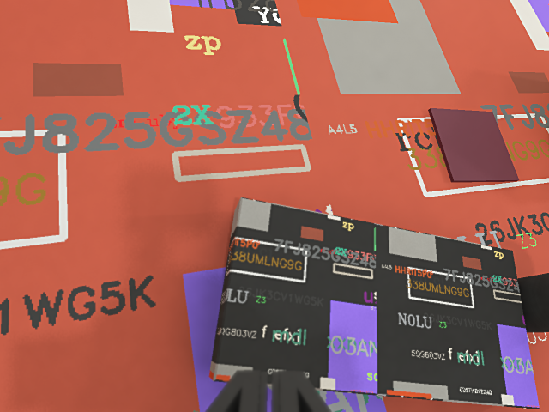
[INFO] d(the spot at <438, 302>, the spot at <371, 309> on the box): 3.7 cm.
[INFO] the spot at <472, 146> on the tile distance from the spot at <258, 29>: 16.5 cm.
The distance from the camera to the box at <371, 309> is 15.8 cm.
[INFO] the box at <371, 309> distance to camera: 15.8 cm.
